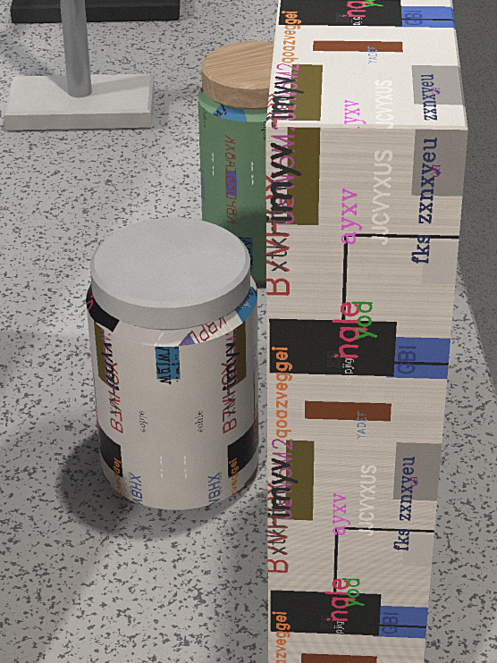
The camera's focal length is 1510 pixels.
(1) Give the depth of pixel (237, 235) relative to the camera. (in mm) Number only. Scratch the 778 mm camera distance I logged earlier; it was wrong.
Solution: 836
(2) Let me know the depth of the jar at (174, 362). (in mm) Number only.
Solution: 650
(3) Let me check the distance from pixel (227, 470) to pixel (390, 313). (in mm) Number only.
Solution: 264
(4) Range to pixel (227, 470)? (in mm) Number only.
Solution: 698
